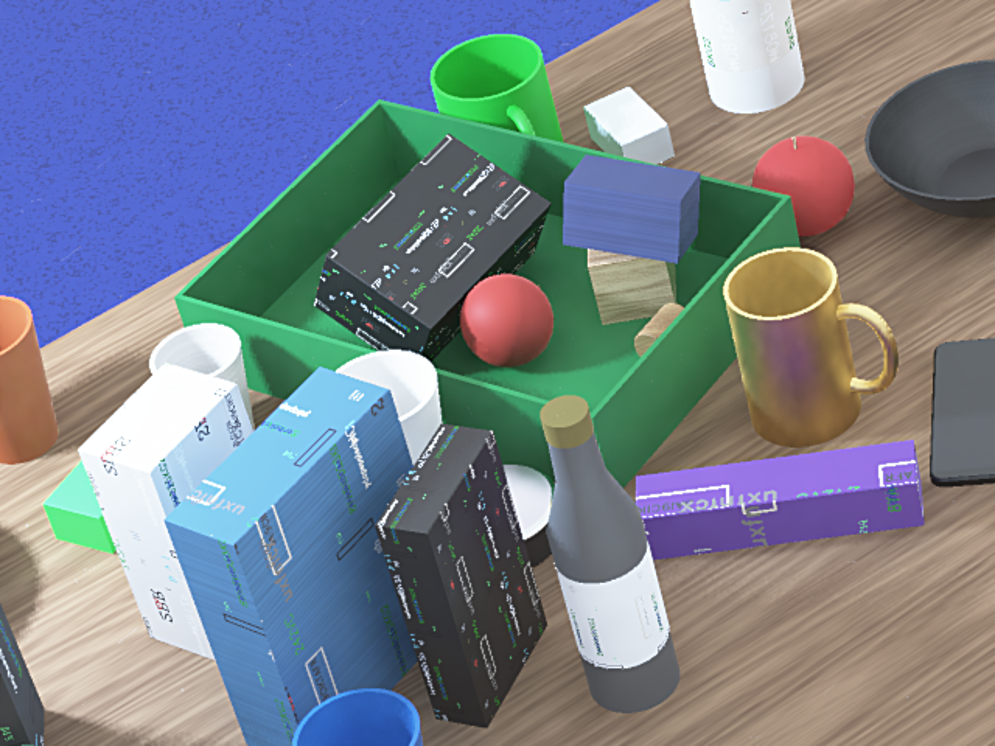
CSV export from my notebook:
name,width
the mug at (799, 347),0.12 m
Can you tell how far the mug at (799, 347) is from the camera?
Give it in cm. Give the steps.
True size ≈ 12.0 cm (given)
Edge pixels: (739, 359), (888, 326)
Size in pixels = √((888 − 739)² + (359 − 326)²) = 153 px
Focal length ≈ 3380 px
Depth = focal length × true size ÷ size in pixels = 3380 × 12.0 ÷ 153 = 265.1 cm
